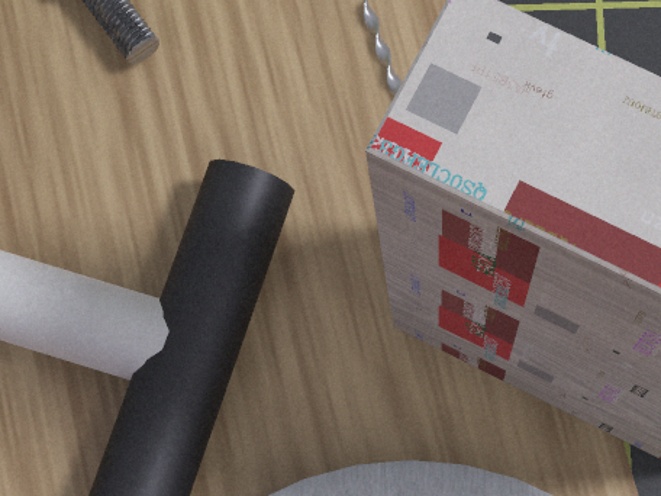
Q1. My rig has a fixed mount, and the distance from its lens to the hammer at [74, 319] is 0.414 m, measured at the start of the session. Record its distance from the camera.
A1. 0.414 m

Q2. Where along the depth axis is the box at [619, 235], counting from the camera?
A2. 0.26 m

